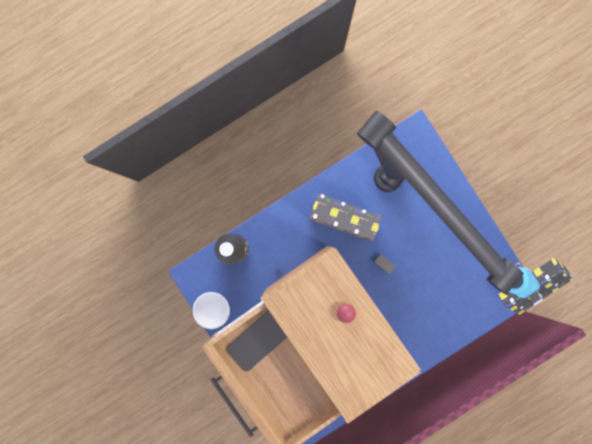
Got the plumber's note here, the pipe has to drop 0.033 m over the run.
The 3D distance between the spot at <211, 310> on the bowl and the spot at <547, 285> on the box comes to 0.87 m.
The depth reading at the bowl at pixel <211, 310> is 2.57 m.
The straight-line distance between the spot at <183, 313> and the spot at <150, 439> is 0.44 m.
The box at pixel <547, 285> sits 2.33 m from the camera.
